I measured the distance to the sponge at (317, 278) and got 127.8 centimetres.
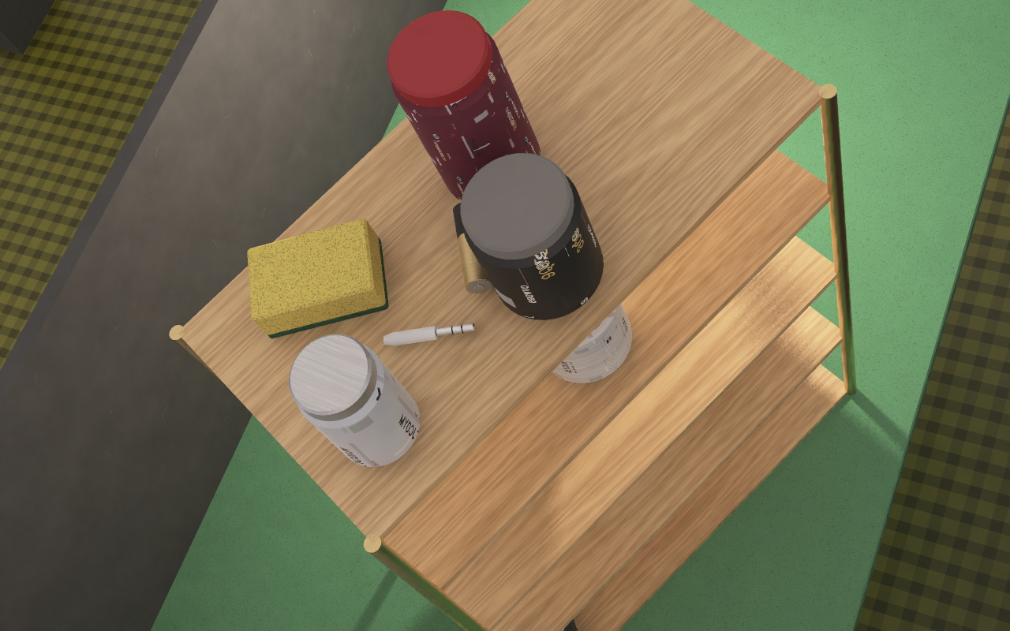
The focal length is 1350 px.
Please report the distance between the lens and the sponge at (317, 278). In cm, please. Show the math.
Distance = 127.8 cm (as stated)
No estimate is needed, so the answer is 127.8 cm.
